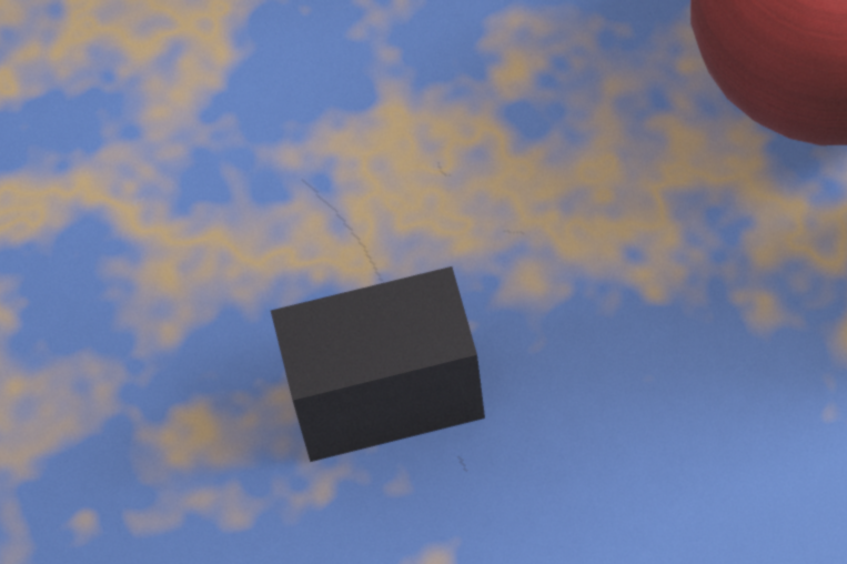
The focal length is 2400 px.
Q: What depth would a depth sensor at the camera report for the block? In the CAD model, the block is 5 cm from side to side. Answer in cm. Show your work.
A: Physical size = 5.0 cm, as given
Endpoints: (289, 386), (472, 340)
Size in the image = sqrt((472 - 289)**2 + (386 - 340)**2) = 189 px
Distance from the camera = focal length * physical size / size in the image = 2400 * 5.0 / 189 = 63.5 cm
